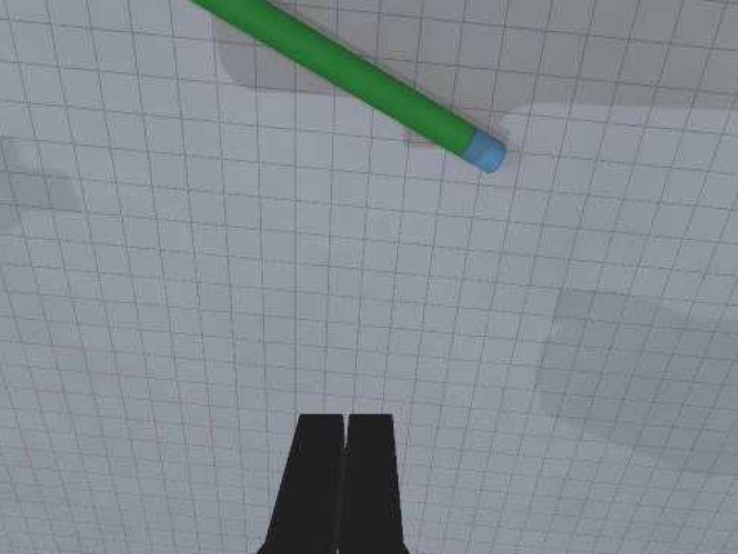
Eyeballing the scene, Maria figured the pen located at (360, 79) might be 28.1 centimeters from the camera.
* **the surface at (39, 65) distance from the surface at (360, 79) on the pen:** 10.5 centimeters
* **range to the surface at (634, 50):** 17.3 centimeters
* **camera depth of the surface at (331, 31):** 17.9 centimeters
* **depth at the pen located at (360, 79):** 17.5 centimeters
